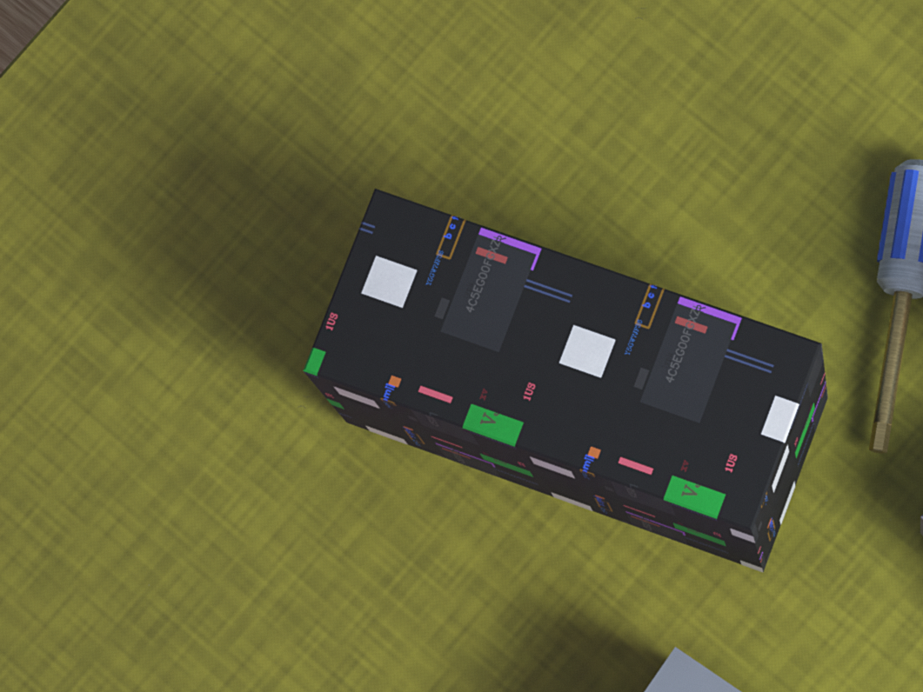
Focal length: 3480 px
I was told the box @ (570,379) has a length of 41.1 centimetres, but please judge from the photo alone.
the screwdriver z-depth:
122.2 centimetres
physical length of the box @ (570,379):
17.4 centimetres
